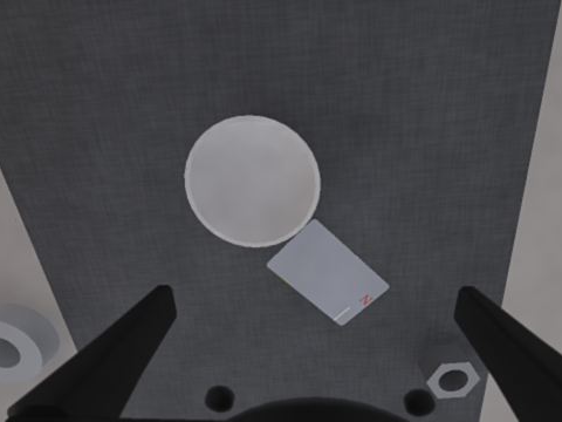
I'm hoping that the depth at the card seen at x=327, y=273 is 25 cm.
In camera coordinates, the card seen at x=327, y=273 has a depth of 23 cm.
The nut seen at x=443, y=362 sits 23.2 cm from the camera.
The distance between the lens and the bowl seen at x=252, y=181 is 20.4 cm.
